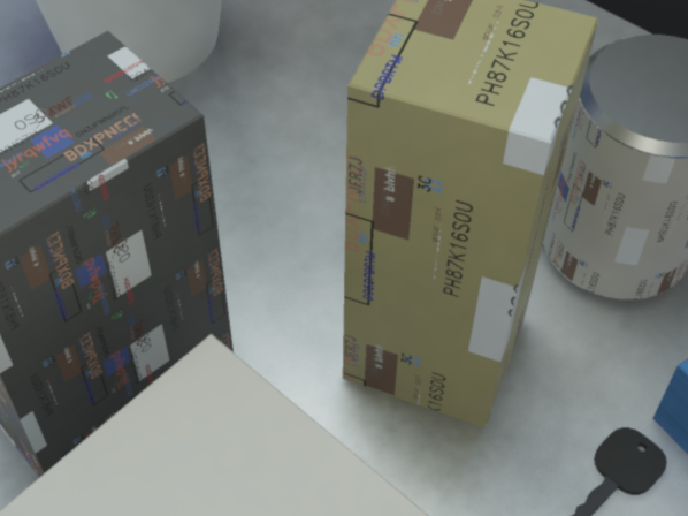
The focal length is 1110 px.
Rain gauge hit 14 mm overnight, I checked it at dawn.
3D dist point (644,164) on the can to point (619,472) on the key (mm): 134
